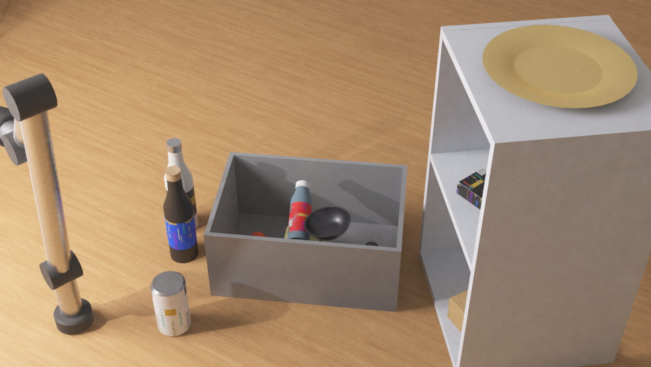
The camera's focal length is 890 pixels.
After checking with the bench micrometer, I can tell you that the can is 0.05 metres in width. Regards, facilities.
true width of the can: 0.05 metres.
